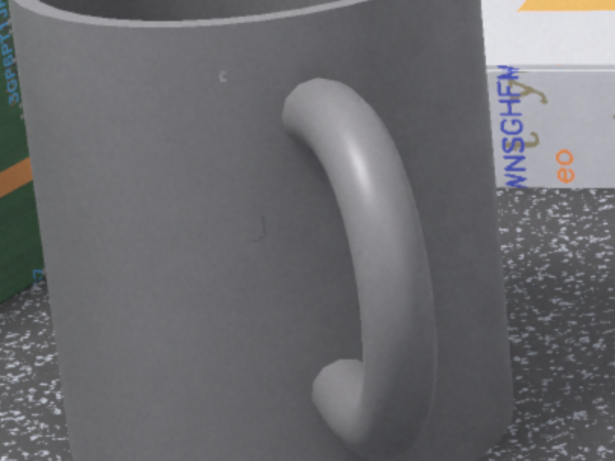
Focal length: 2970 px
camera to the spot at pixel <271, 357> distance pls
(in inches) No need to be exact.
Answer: 17 inches
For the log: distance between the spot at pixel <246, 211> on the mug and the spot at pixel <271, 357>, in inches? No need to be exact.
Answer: 1 inch
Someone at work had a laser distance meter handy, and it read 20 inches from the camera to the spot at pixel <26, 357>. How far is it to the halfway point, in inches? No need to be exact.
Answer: 10 inches
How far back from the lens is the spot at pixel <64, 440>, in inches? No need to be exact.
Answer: 19 inches
